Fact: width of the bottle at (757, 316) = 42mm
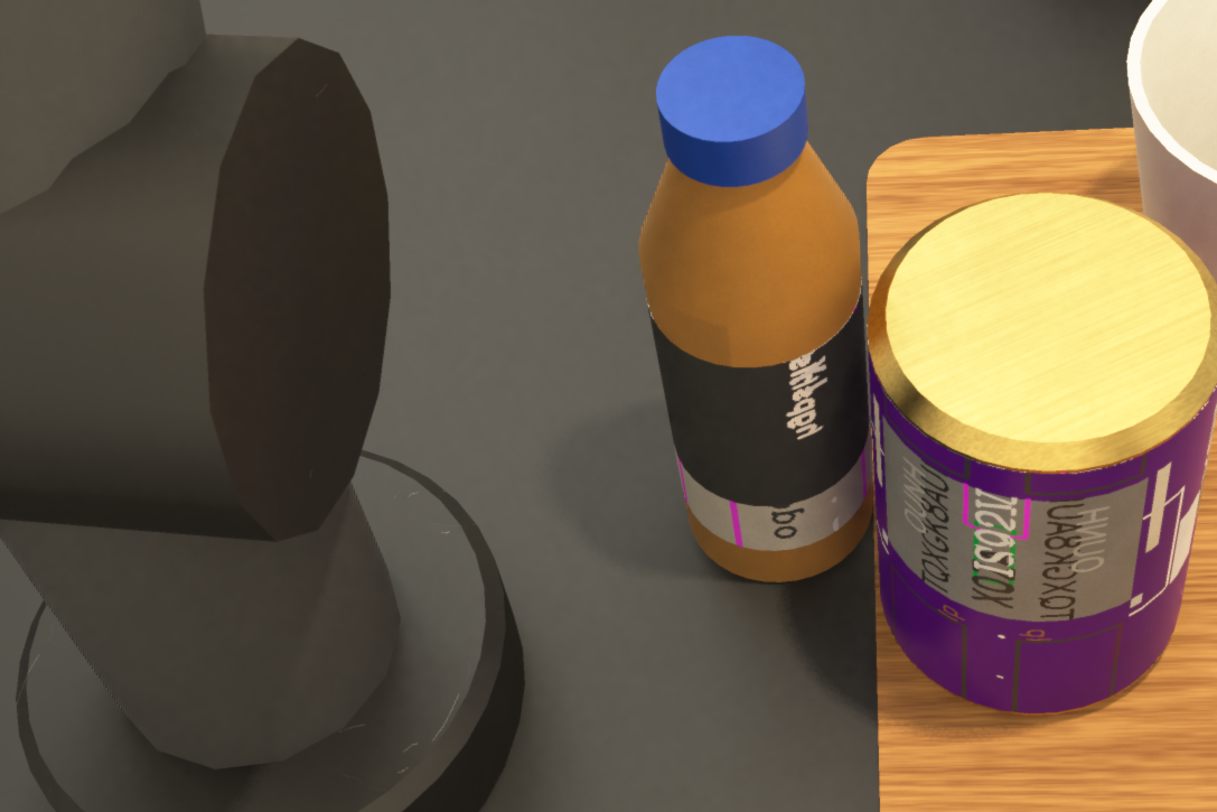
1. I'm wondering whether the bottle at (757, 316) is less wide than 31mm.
no
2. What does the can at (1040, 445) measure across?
63mm
